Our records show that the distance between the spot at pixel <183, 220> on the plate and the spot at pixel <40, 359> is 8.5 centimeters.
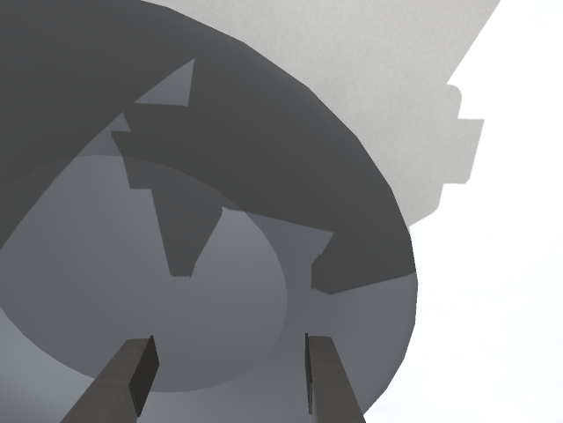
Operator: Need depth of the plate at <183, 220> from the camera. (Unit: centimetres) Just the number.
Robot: 9.9
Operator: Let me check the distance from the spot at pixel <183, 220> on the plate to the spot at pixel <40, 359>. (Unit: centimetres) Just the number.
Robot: 8.5
